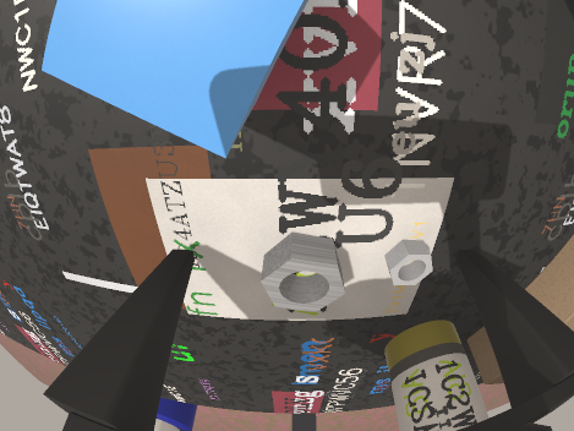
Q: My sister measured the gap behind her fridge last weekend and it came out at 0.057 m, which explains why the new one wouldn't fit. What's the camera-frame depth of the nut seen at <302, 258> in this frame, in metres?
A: 0.089
